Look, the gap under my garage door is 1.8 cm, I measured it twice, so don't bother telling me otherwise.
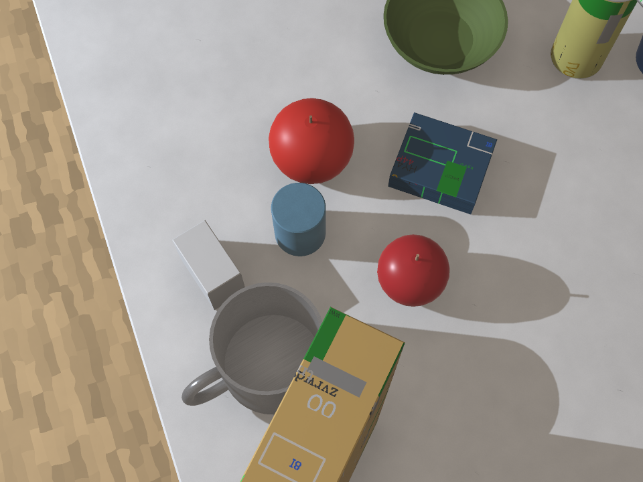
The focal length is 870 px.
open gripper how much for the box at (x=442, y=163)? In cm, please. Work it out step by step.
Depth ≈ 80.7 cm
Opposite edges: (400, 148), (484, 177)
Size in the image = √((484 − 400)² + (177 − 148)²) = 89 px
True size = depth × size in the image ÷ focal length = 80.7 × 89 ÷ 870 = 8.3 cm
